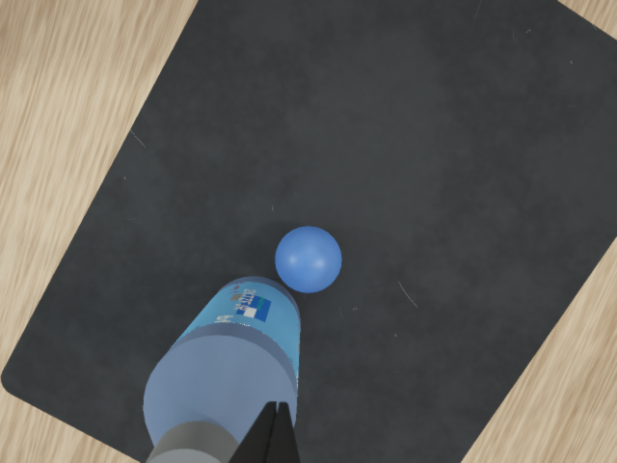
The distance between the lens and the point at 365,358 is 0.256 meters.
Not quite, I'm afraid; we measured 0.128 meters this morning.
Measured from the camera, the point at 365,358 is 0.128 meters away.
